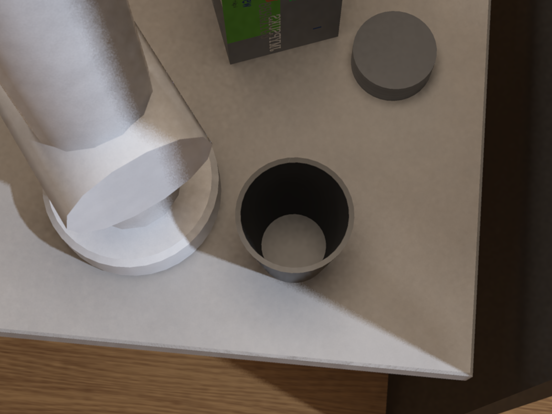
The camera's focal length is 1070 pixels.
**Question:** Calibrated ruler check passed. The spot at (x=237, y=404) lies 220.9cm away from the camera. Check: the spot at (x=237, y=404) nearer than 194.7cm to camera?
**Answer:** no

